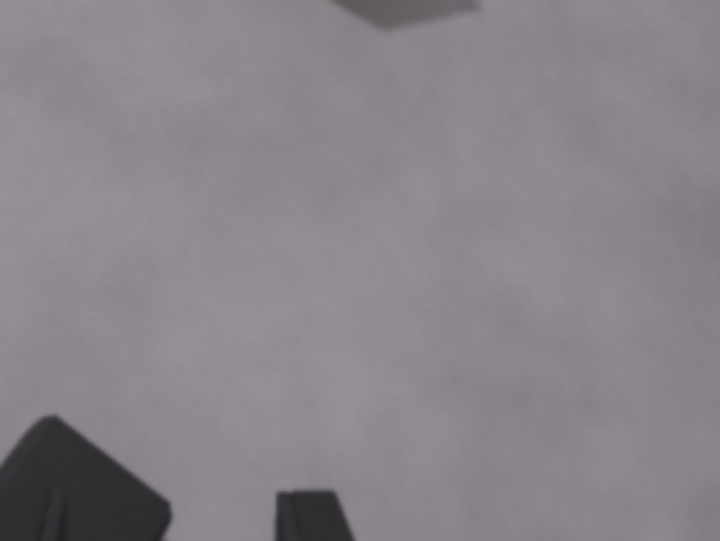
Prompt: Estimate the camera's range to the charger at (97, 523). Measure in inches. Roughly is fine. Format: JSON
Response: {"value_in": 7}

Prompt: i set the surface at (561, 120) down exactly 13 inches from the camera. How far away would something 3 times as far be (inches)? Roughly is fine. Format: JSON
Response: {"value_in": 39}

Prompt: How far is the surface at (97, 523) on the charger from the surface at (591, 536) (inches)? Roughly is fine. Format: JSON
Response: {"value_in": 6}

